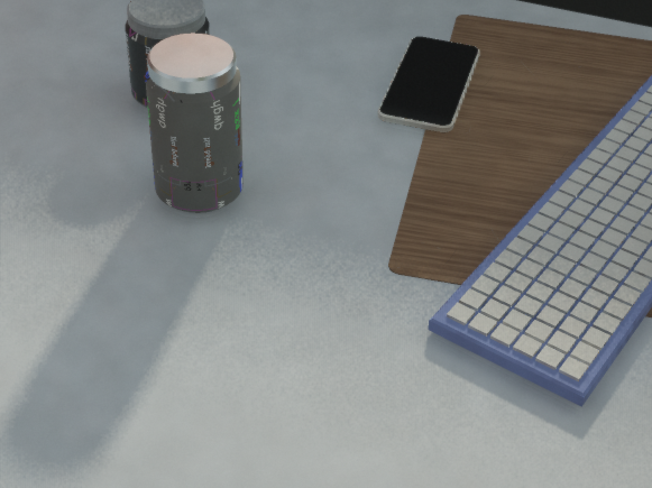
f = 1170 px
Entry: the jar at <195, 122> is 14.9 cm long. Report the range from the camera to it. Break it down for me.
True size ≈ 14.9 cm, as given
Edges: (189, 33), (203, 212)
Apparent size = √((203 − 189)² + (212 − 33)²) = 180 px
Depth = focal length × true size ÷ apparent size = 1170 × 14.9 ÷ 180 = 96.8 cm
